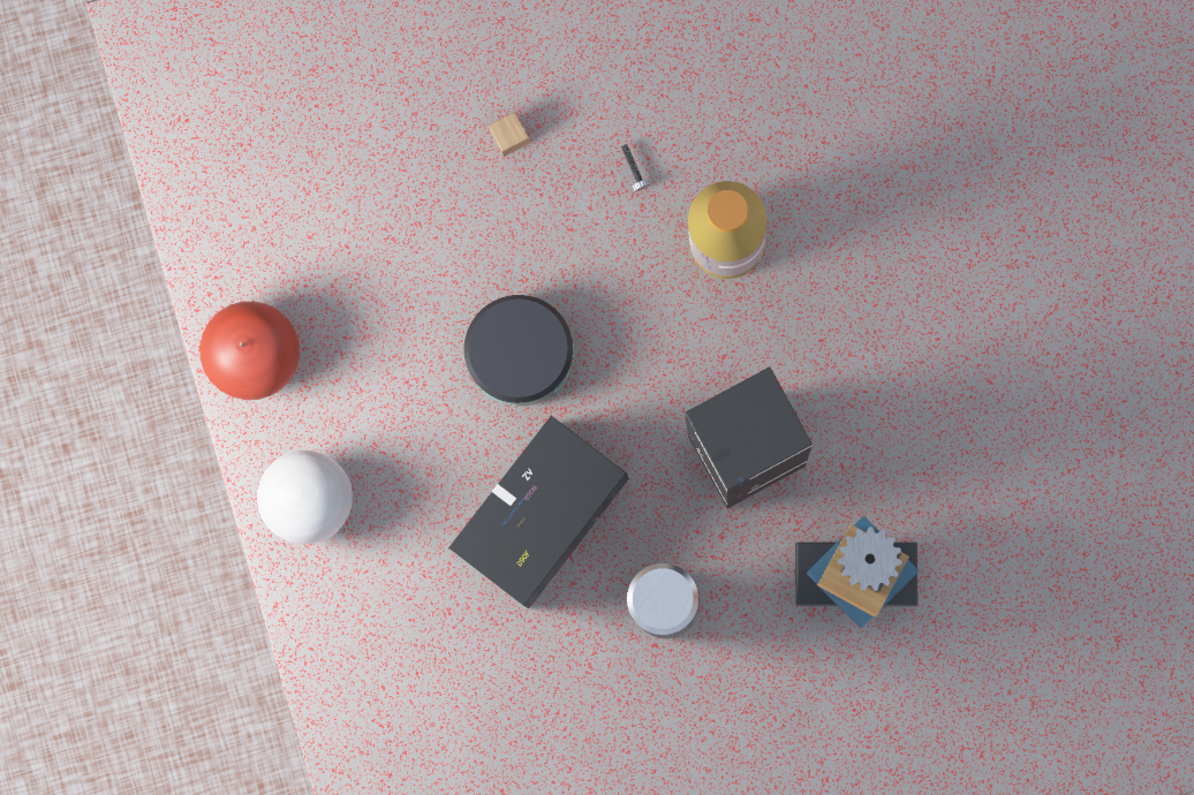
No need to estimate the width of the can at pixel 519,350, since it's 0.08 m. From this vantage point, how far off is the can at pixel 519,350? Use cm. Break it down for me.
Physical size = 8.0 cm, as given
Opposite edges: (480, 311), (558, 389)
Size in pixels = √((558 - 480)² + (389 - 311)²) = 110 px
Focal length ≈ 3070 px
Distance = focal length × physical size / size in pixels = 3070 × 8.0 / 110 = 223.3 cm
